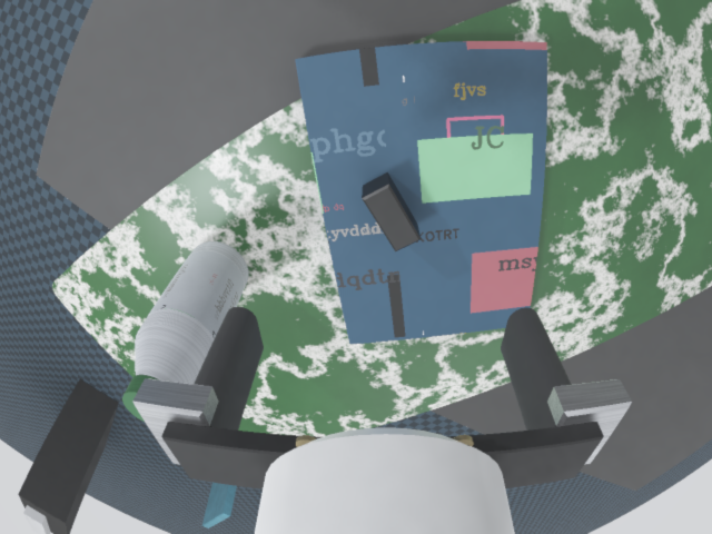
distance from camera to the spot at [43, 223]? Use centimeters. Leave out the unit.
122
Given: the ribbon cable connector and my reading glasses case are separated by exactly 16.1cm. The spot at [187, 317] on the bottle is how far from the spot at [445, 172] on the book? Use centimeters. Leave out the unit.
18.3
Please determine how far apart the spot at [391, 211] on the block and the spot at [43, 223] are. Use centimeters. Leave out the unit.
163.4
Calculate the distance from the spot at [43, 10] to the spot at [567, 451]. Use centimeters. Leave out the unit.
157.9
